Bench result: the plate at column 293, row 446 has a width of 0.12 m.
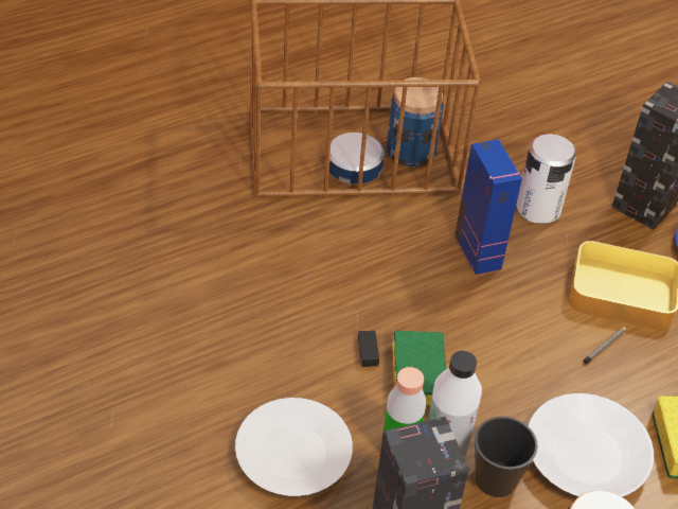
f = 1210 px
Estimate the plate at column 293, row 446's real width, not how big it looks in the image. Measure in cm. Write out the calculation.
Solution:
Real span ≈ 12.0 cm, as given
So the width is 12.0 cm.
